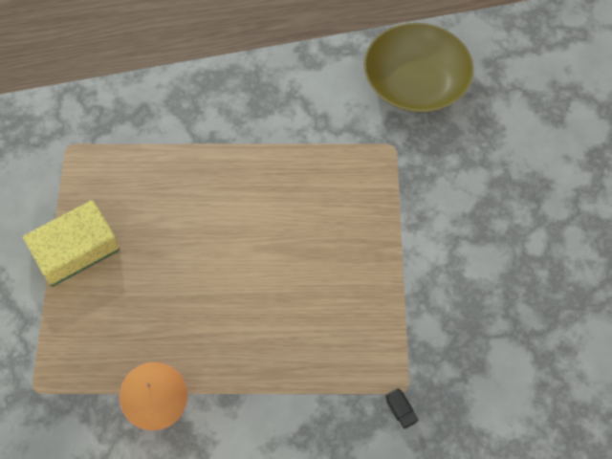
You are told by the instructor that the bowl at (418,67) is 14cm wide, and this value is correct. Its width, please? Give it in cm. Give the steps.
True size ≈ 14.0 cm, as given
No estimate is needed, so the answer is 14.0 cm.
